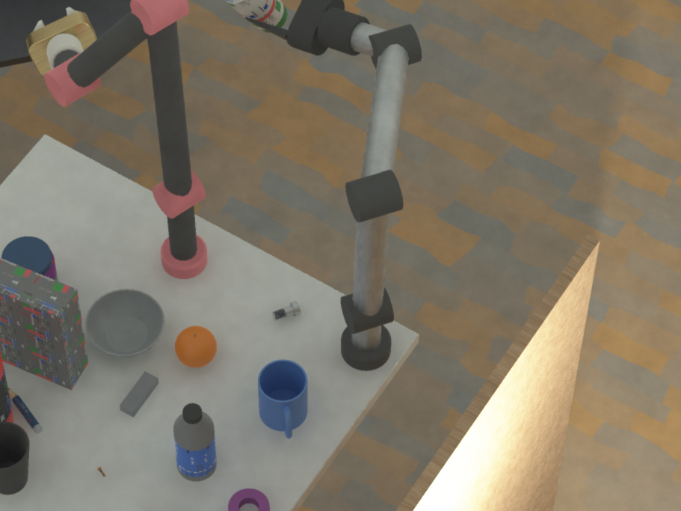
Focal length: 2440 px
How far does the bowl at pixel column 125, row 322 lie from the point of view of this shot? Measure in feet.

~13.2 ft.

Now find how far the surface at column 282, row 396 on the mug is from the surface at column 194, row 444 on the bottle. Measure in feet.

~0.8 ft.

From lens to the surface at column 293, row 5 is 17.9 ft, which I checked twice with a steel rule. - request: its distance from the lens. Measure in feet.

17.9 ft.

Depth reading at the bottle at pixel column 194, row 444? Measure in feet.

~12.8 ft.

